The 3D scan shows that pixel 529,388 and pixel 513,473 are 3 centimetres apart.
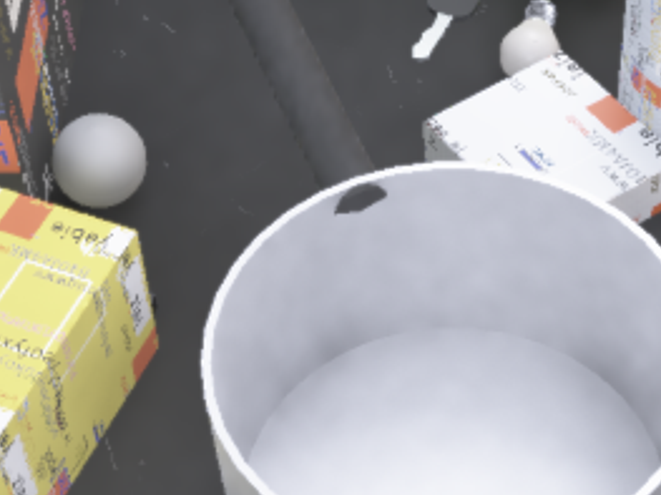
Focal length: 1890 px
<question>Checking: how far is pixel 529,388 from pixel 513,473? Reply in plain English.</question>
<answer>A straight line from pixel 529,388 to pixel 513,473 would be 3 centimetres long.</answer>
